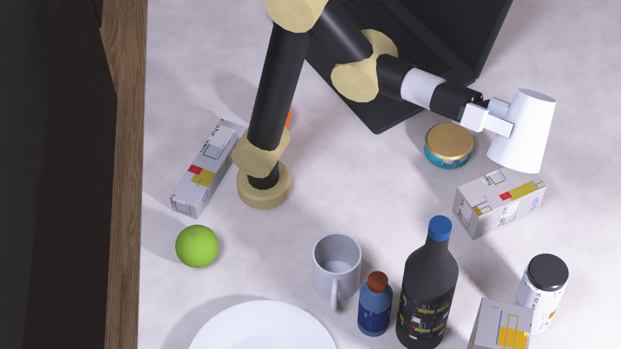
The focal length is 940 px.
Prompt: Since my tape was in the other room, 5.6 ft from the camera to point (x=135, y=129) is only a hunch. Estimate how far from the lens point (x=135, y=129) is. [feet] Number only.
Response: 9

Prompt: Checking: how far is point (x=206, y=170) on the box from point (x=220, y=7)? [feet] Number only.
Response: 1.4

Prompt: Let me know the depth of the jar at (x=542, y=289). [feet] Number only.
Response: 4.4

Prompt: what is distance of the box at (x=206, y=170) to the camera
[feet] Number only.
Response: 5.3

